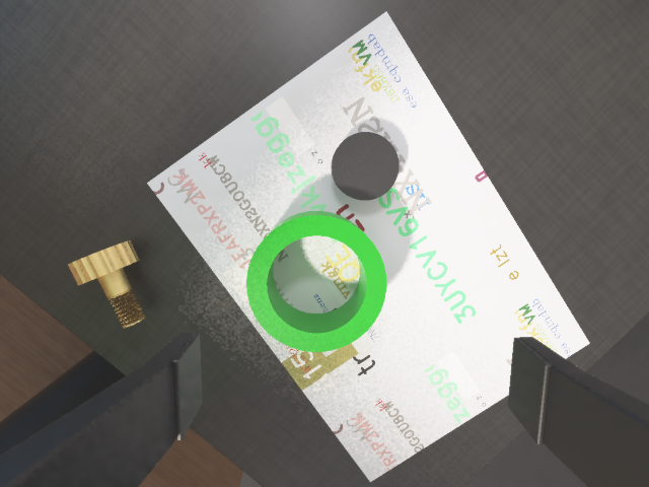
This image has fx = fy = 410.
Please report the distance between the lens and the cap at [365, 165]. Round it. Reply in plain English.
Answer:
33 cm, roughly.
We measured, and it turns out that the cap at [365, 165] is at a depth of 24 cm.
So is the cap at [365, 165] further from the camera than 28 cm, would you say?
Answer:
No.
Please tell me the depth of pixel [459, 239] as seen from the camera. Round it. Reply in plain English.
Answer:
The camera is 26 cm from pixel [459, 239].
